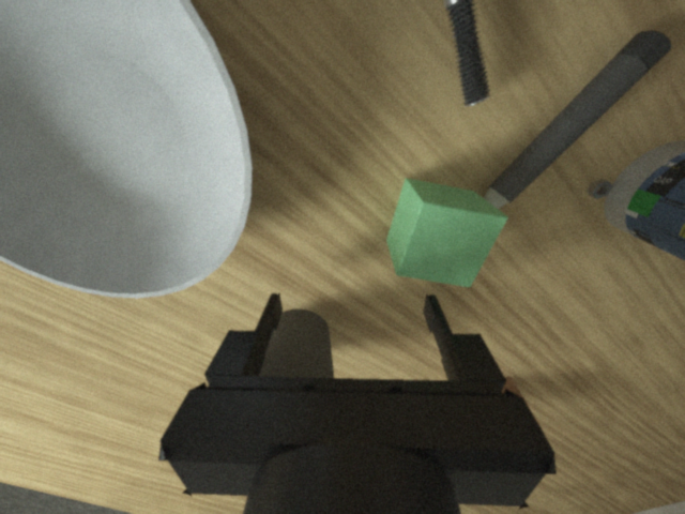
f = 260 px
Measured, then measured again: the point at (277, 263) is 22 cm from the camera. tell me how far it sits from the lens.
22 cm
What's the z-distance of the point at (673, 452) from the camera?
37.4 cm
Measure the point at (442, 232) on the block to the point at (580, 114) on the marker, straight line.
10 cm
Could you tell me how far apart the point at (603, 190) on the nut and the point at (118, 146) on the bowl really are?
32.5 cm
